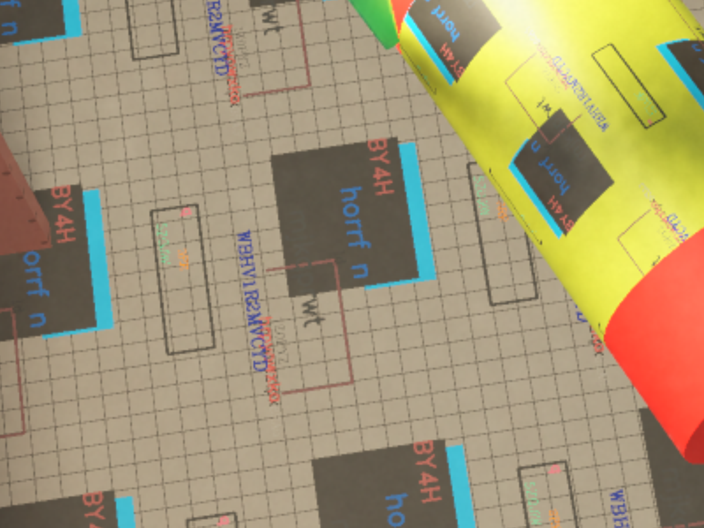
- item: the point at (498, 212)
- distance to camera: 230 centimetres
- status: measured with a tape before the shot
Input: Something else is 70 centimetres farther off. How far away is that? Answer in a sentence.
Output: It works out to 300 centimetres.
